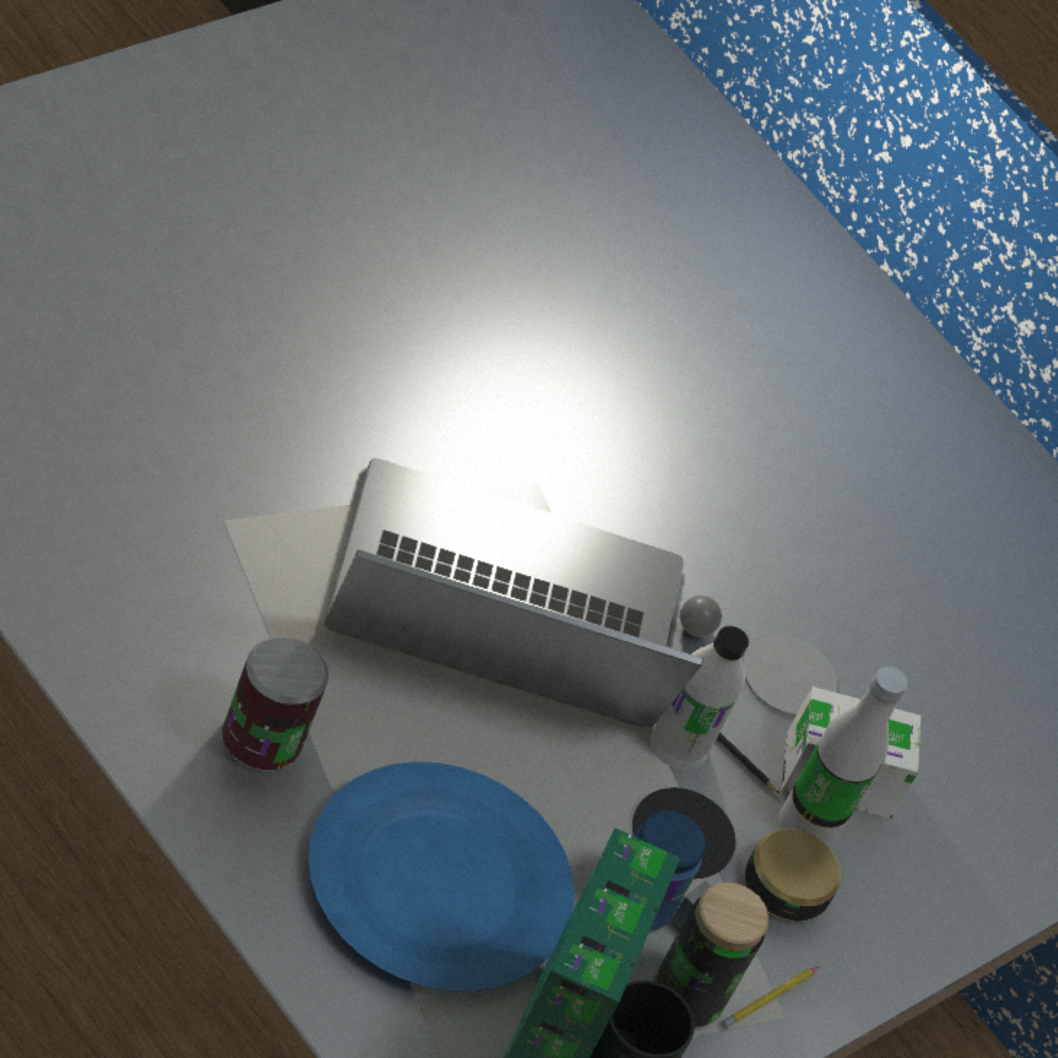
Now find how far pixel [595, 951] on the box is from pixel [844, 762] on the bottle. About 0.41 metres
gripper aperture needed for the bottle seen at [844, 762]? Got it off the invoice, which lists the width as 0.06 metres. 0.06 metres
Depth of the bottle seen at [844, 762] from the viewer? About 3.47 metres
